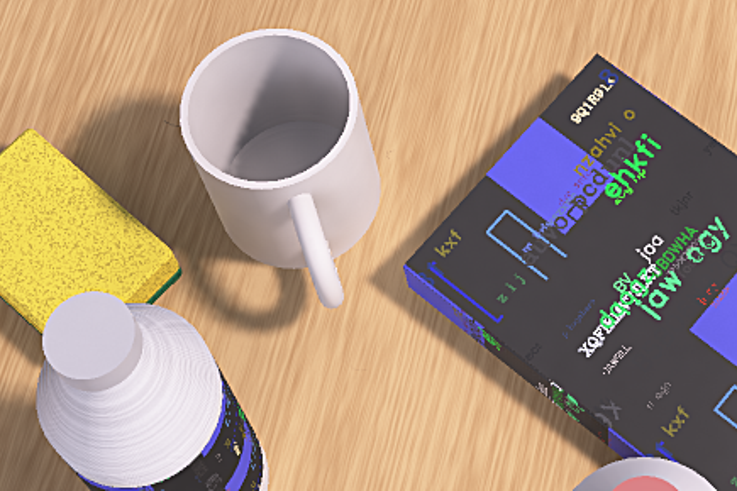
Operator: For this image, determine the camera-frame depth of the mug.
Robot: ~35.4 in.
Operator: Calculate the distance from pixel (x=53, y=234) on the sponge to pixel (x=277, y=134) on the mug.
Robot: ~4.1 in.
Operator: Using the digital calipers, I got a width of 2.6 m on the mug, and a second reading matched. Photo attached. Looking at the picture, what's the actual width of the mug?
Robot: That 2.6 m doesn't fit this picture. I'd estimate 2.6 in.
